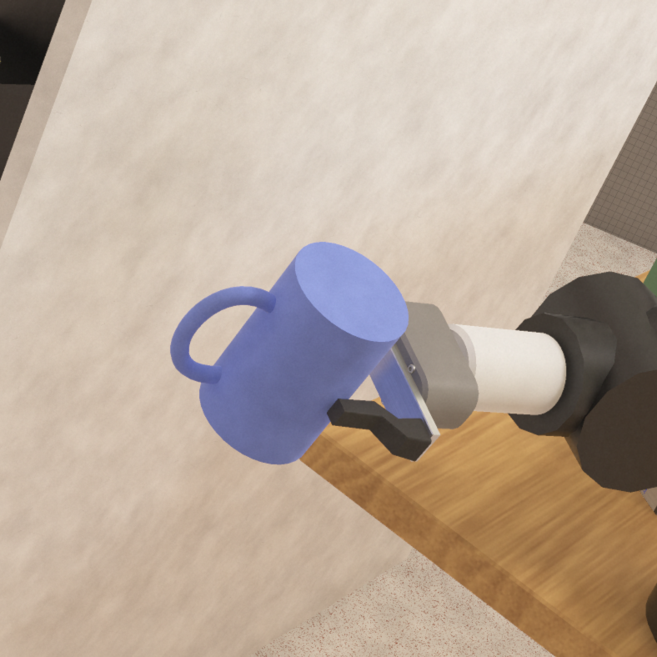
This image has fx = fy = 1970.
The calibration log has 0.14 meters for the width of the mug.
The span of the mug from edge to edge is 0.14 meters.
